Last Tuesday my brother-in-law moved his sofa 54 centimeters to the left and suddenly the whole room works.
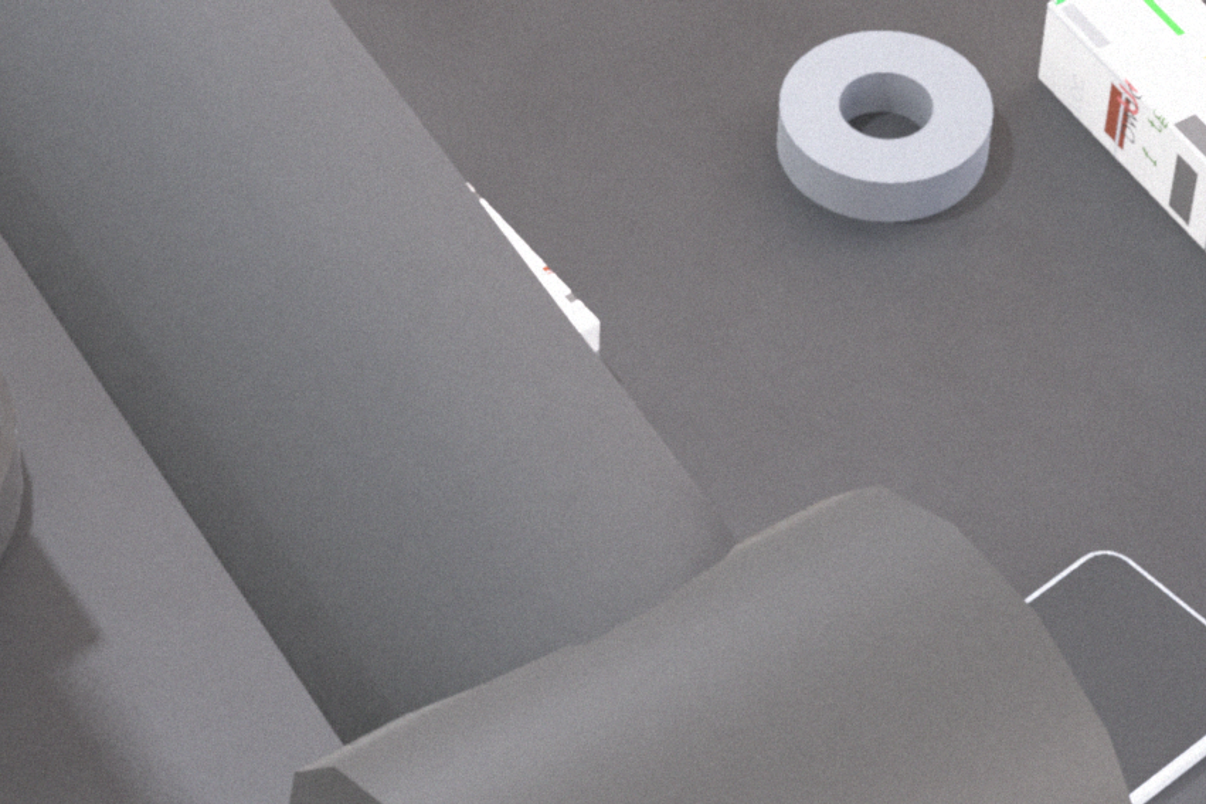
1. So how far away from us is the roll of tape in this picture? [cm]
Approximately 142 centimeters.
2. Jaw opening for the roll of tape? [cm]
Approximately 7 centimeters.
